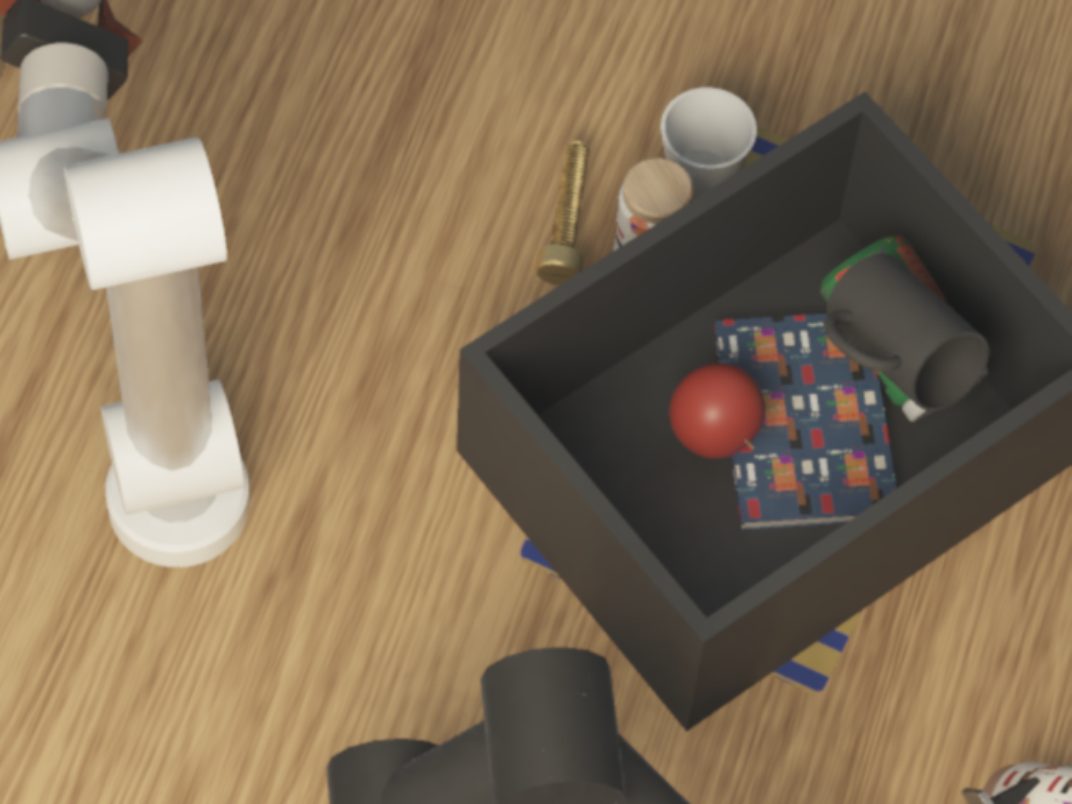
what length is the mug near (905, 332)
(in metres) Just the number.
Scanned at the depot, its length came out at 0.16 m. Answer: 0.16
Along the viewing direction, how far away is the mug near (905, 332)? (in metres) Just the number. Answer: 3.21
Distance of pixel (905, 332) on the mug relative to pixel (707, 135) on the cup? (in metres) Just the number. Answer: 0.42
